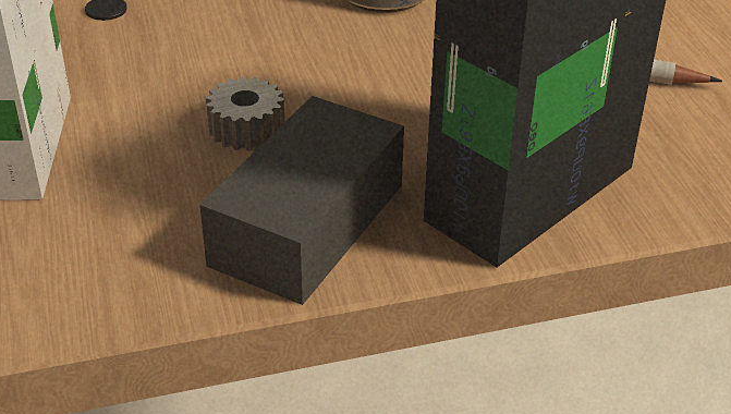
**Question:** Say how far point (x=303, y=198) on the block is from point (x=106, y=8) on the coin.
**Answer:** about 0.217 m

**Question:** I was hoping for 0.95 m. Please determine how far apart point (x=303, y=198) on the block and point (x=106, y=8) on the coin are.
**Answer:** about 0.217 m

